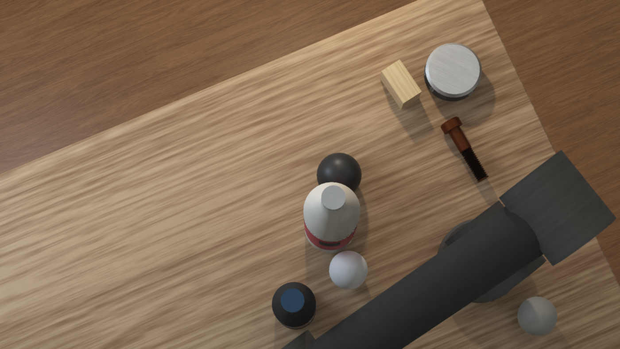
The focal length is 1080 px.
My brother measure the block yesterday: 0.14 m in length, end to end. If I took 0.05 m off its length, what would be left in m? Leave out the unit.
0.09
